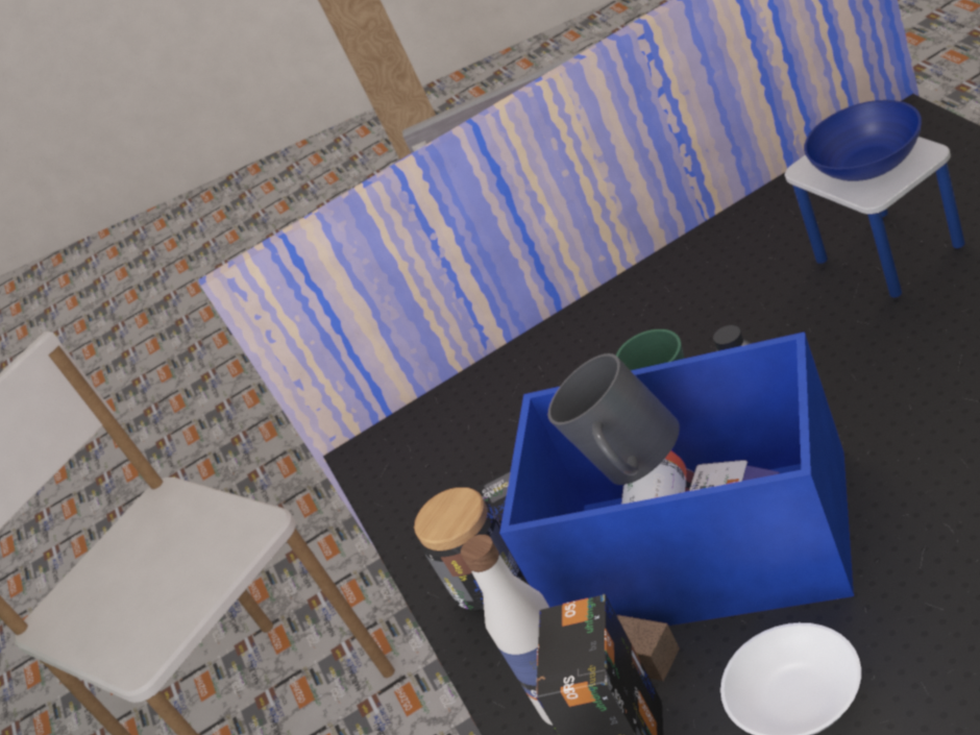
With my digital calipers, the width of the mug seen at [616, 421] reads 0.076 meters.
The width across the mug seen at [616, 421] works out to 0.076 meters.
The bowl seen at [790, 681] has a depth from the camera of 1.126 meters.
